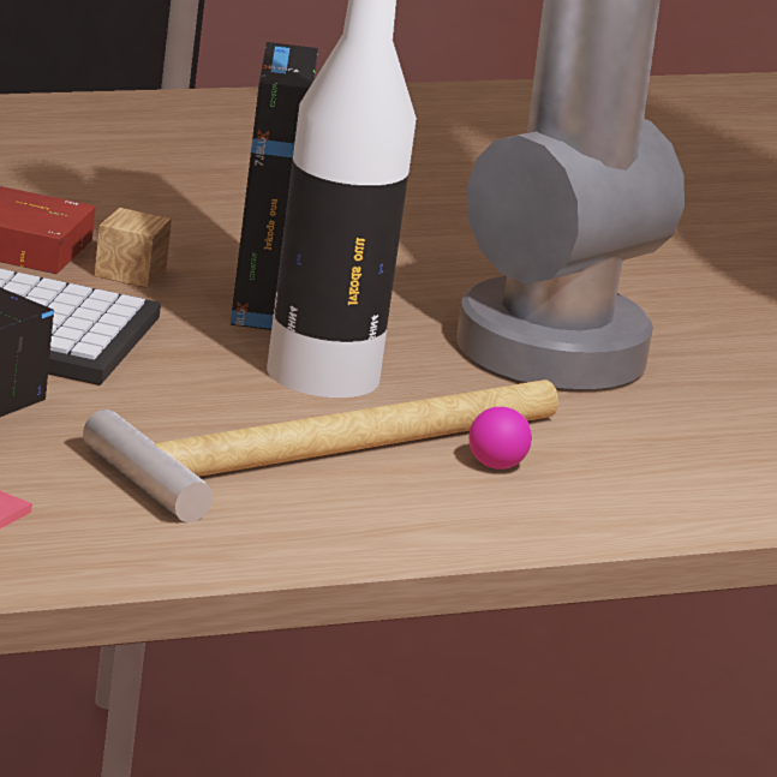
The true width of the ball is 4 cm.
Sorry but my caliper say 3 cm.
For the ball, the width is 3 cm.
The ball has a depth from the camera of 161 cm.
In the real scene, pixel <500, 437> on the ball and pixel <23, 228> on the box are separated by 33 cm, point to point.
